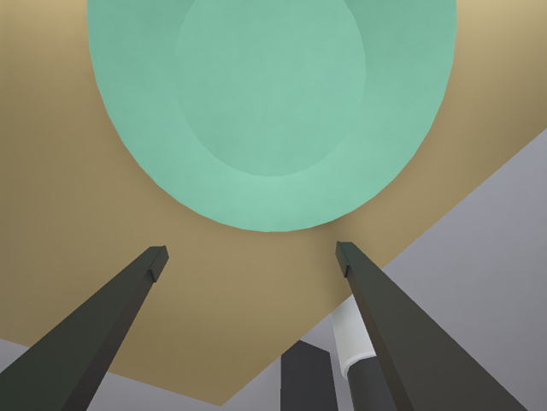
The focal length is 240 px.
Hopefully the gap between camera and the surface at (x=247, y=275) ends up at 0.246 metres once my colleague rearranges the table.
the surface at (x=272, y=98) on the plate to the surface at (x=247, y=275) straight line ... 0.184 metres
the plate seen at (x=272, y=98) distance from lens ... 0.178 metres
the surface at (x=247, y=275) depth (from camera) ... 0.273 metres
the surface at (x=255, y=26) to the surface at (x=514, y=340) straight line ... 2.003 metres
